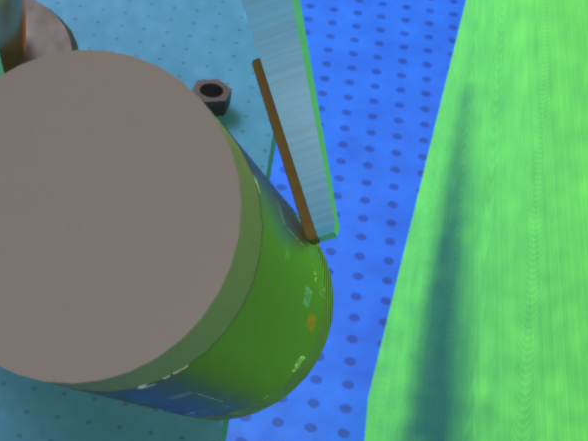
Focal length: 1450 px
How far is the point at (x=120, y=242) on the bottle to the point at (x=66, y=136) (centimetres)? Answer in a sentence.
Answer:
The straight-line distance between the point at (x=120, y=242) on the bottle and the point at (x=66, y=136) is 1.7 centimeters.
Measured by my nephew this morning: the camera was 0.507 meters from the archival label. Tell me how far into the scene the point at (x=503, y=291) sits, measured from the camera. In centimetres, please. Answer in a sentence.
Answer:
The distance from the camera to the point at (x=503, y=291) is 77.8 centimeters.
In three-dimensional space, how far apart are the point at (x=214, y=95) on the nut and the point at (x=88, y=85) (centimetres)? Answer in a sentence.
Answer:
The Euclidean distance from the point at (x=214, y=95) on the nut to the point at (x=88, y=85) measures 58.3 centimeters.
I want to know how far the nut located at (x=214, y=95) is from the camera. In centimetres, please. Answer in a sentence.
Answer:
The depth at the nut located at (x=214, y=95) is 77.5 centimeters.
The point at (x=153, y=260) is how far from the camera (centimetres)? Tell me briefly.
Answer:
The point at (x=153, y=260) is at a depth of 18.8 centimeters.
